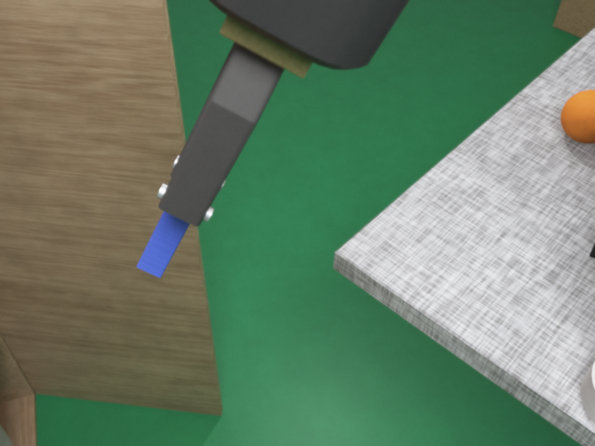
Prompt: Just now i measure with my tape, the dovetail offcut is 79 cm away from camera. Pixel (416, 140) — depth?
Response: 183.3 cm.

